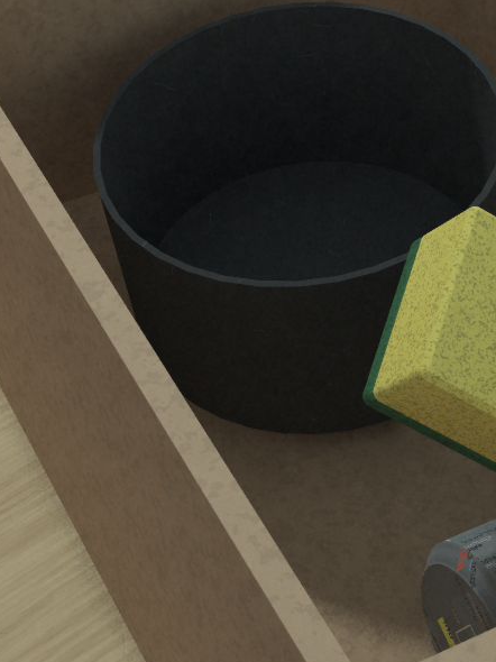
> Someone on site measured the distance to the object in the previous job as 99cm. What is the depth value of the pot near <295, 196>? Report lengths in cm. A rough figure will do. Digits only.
75
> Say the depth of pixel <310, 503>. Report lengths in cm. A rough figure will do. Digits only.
64
